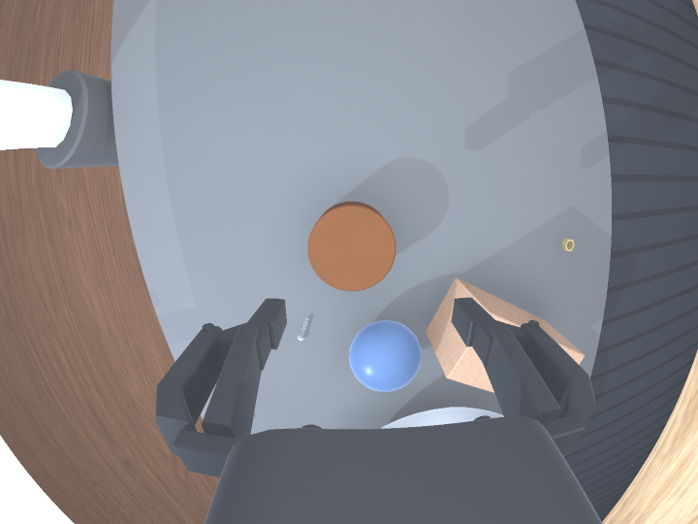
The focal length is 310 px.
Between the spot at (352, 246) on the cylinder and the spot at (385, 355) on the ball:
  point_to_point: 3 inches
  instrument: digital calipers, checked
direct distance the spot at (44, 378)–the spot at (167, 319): 94 inches.
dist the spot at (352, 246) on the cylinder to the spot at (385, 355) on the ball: 3 inches.
